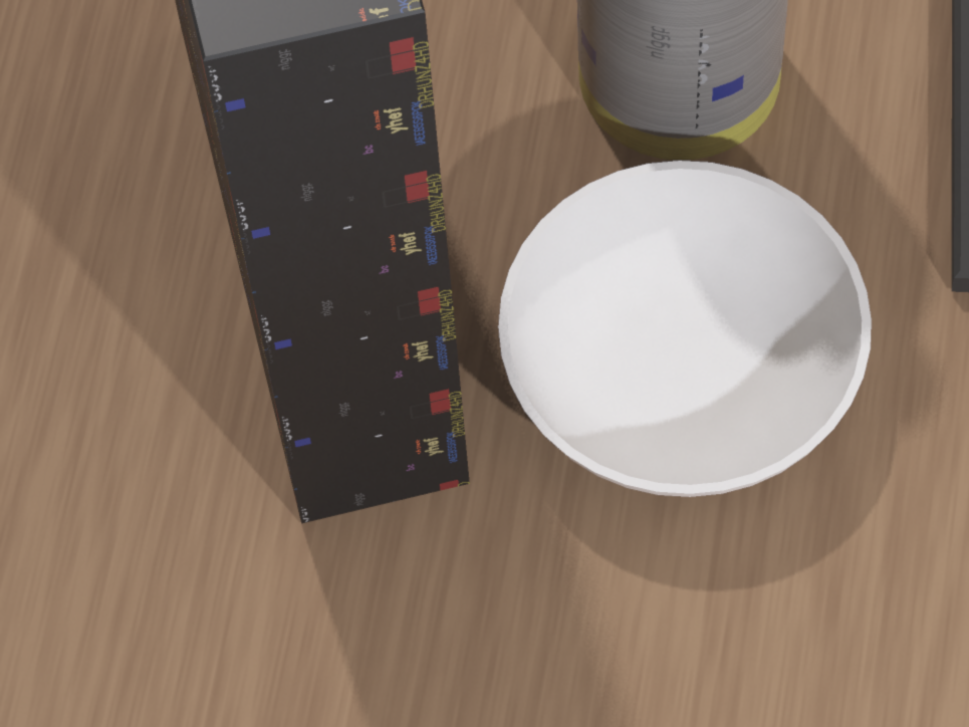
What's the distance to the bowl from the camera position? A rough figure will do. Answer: approximately 111 centimetres
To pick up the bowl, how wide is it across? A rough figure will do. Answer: approximately 12 centimetres
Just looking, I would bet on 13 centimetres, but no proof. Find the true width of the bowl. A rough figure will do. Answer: approximately 12 centimetres
